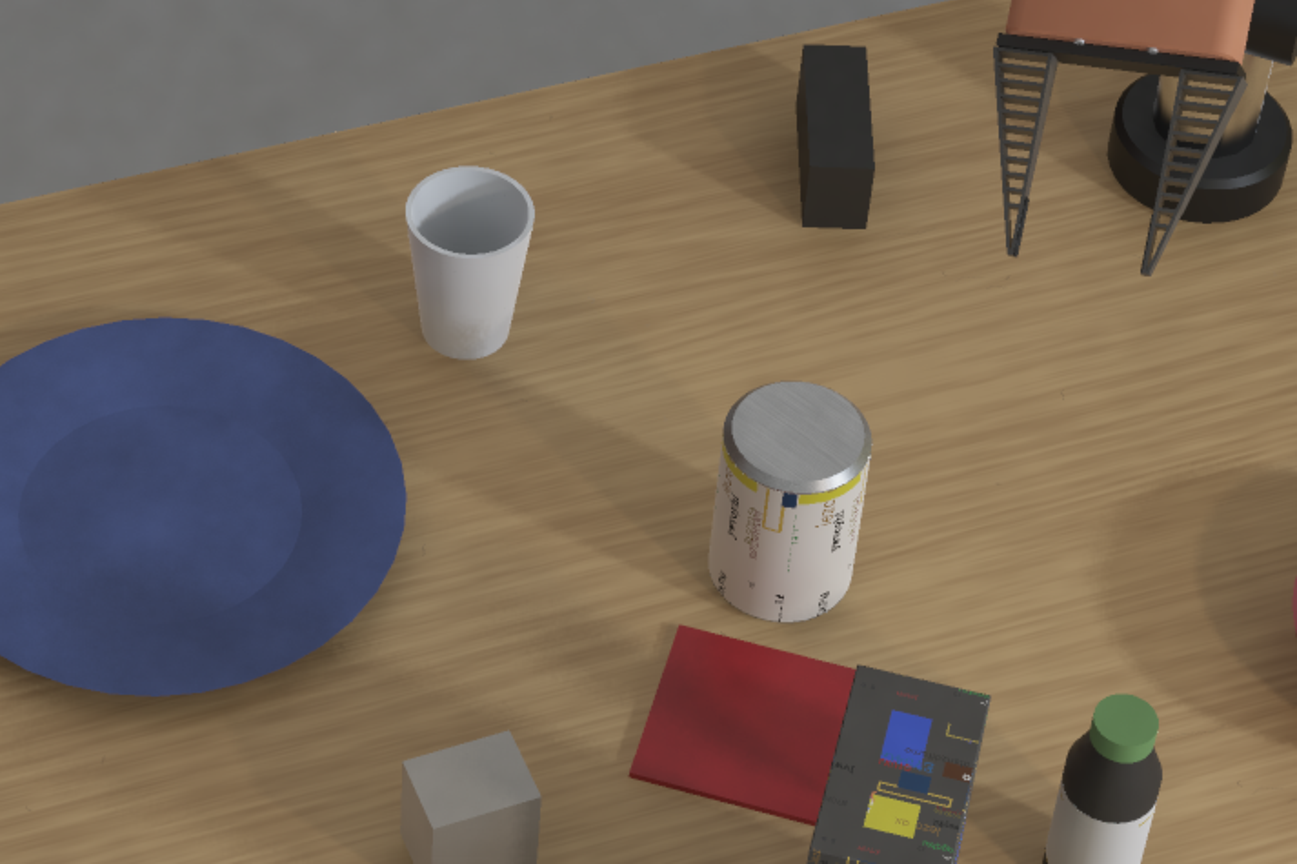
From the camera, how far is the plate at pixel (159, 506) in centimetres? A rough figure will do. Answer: 201 cm.
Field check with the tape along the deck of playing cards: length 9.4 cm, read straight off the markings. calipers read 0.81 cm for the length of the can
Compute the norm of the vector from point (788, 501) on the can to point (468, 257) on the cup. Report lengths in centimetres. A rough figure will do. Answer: 23 cm.
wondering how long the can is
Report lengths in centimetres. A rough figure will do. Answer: About 13 cm, going by the photo. Is 0.81 cm a typo?
